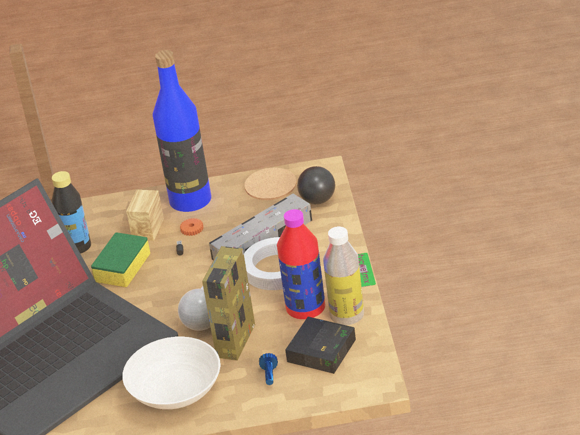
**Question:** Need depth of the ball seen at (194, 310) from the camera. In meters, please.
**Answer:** 2.46 m

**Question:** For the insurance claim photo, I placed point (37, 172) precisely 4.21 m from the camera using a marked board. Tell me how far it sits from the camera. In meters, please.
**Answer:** 4.21 m

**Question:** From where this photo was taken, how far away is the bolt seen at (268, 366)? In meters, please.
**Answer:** 2.39 m

